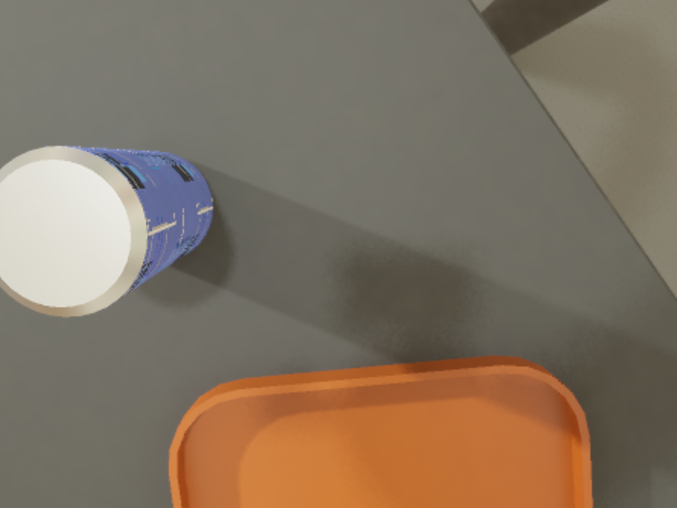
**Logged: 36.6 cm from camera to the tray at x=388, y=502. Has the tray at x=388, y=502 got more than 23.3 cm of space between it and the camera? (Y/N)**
Y

